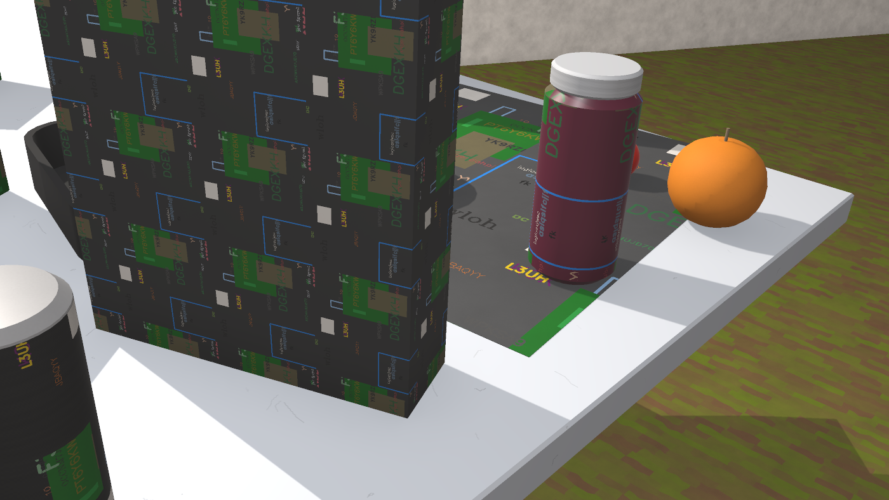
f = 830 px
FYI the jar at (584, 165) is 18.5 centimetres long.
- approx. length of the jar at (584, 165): 18.5 centimetres
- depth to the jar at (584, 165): 63.2 centimetres
